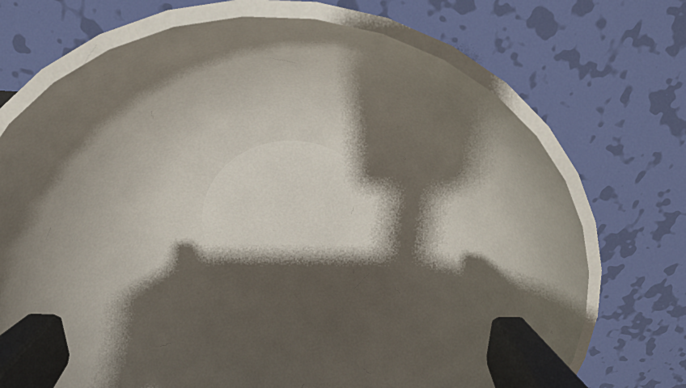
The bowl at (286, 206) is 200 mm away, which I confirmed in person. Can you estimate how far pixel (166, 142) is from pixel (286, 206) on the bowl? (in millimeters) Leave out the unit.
50
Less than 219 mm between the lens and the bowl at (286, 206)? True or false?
true
